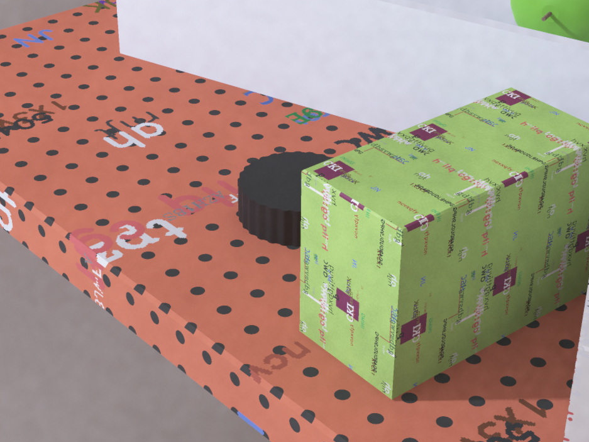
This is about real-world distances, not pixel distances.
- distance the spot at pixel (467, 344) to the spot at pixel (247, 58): 27.4 cm
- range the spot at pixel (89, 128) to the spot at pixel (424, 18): 19.5 cm
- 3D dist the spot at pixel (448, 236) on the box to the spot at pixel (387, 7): 21.8 cm
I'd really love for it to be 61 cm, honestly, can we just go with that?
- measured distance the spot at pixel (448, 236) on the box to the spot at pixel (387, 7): 21.8 cm
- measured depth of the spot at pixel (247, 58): 72.9 cm
